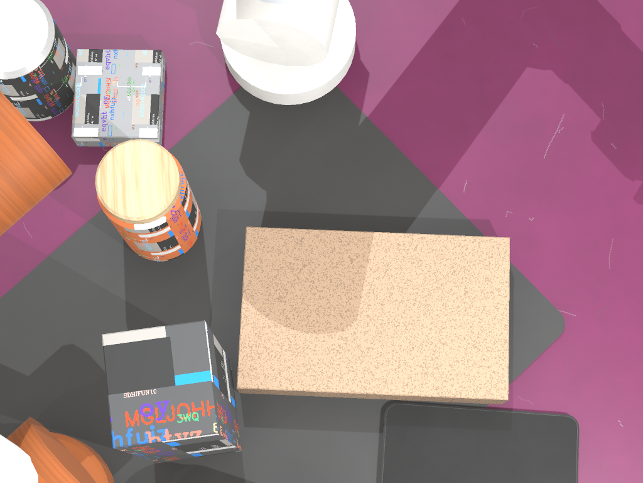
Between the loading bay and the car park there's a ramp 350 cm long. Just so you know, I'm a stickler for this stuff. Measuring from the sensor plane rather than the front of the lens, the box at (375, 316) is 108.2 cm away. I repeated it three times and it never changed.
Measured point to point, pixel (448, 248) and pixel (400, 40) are 22.6 cm apart.
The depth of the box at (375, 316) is 108.2 cm.
